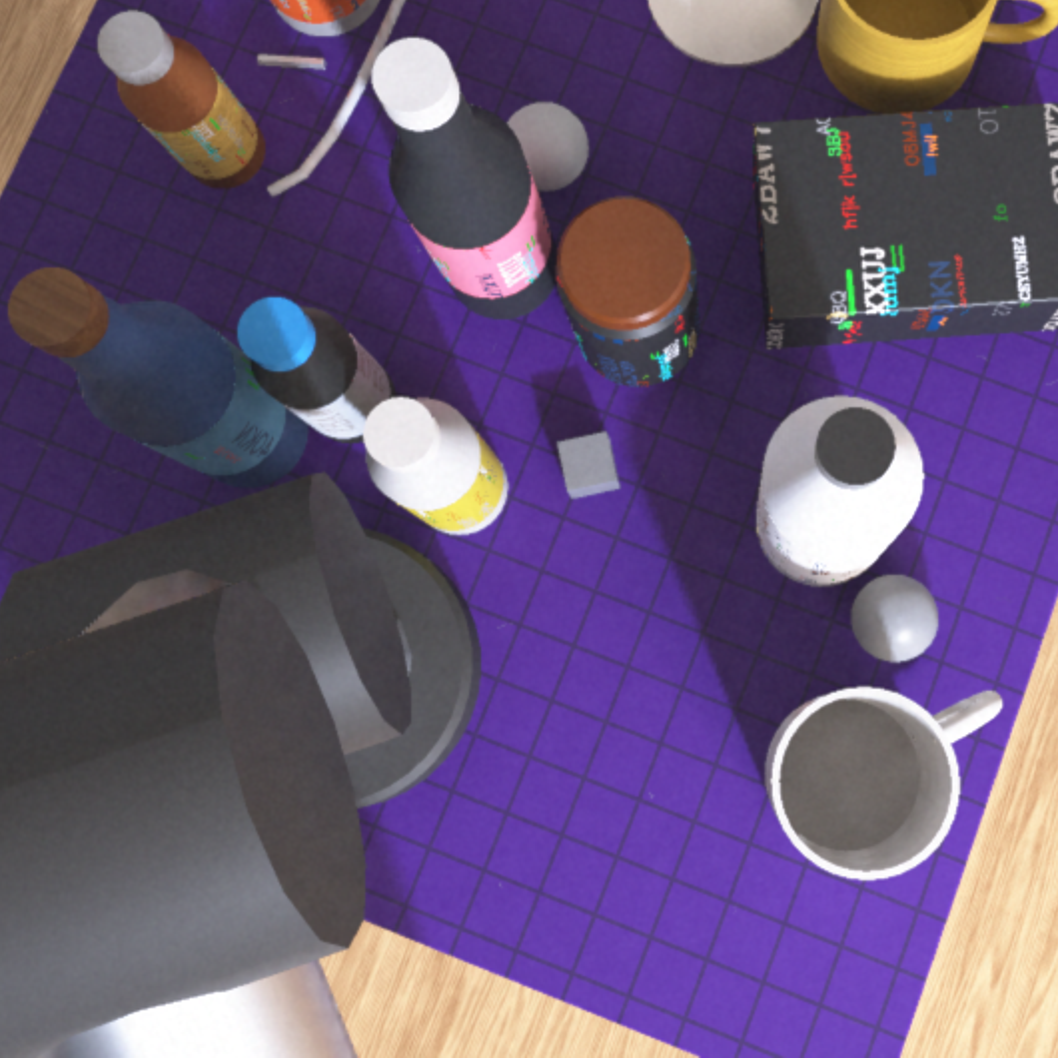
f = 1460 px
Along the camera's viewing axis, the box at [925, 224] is 72 centimeters out.
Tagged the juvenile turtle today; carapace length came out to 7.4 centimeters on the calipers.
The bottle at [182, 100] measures 4.3 centimeters across.
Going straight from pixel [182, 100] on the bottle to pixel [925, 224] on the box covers 36.1 centimeters.
